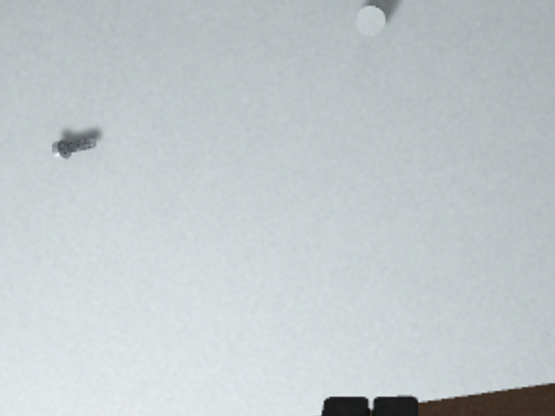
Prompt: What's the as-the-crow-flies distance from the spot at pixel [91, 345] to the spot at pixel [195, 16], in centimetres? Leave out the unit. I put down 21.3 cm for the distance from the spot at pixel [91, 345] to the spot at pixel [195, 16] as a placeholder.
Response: 23.8

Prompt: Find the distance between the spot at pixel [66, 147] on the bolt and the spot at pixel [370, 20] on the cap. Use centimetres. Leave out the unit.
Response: 19.5

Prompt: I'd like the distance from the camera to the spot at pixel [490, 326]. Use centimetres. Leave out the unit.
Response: 33.4

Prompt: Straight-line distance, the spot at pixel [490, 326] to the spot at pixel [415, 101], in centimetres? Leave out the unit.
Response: 16.3

